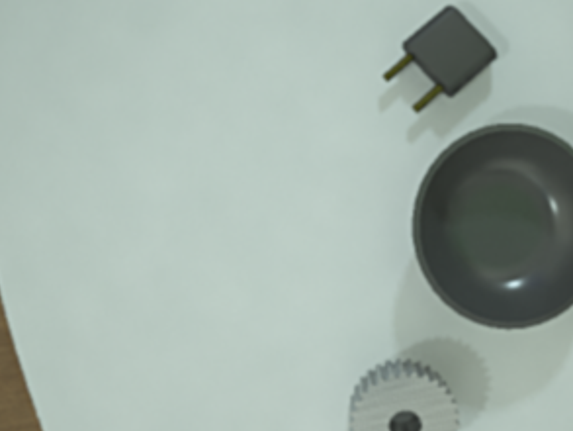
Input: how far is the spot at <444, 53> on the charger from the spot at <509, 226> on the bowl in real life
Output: 8.2 centimeters.
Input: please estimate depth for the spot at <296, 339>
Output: 25.4 centimeters.
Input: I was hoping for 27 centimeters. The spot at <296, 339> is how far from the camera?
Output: 25.4 centimeters.
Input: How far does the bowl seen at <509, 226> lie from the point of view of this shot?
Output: 23.9 centimeters.
